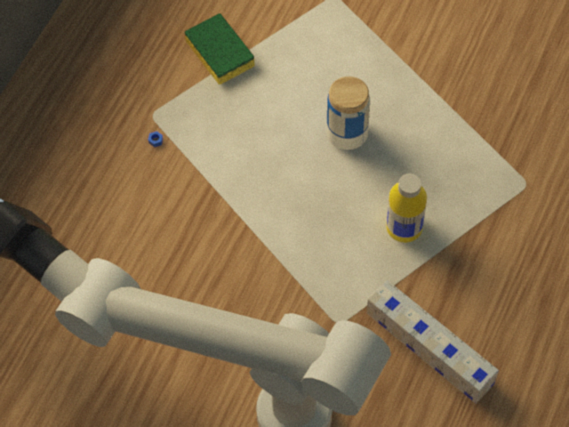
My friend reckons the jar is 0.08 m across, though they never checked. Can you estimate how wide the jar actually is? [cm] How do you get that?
Distance from the camera ≈ 196.6 cm
Edge pixels: (327, 112), (369, 113)
Apparent size = √((369 - 327)² + (113 - 112)²) = 42 px
Focal length ≈ 1400 px
Real size = distance from the camera · apparent size / focal length = 196.6 · 42 / 1400 = 5.9 cm
